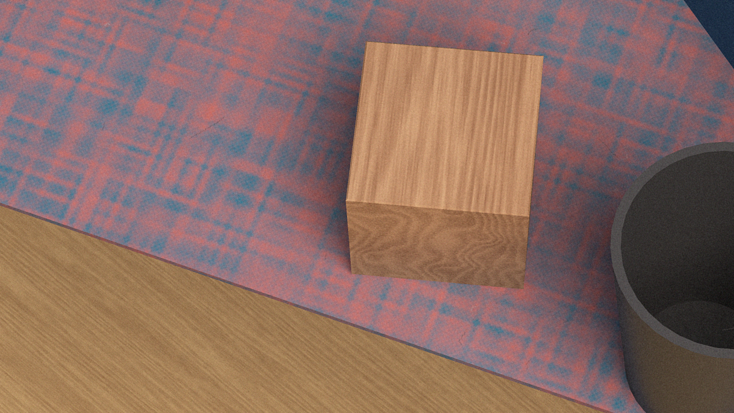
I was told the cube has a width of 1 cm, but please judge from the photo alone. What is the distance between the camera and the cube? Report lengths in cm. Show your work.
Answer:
True size ≈ 5.7 cm
Endpoints: (351, 156), (533, 172)
Apparent size = √((533 − 351)² + (172 − 156)²) = 183 px
Focal length ≈ 2450 px
Depth = focal length × true size ÷ apparent size = 2450 × 5.7 ÷ 183 = 76.3 cm
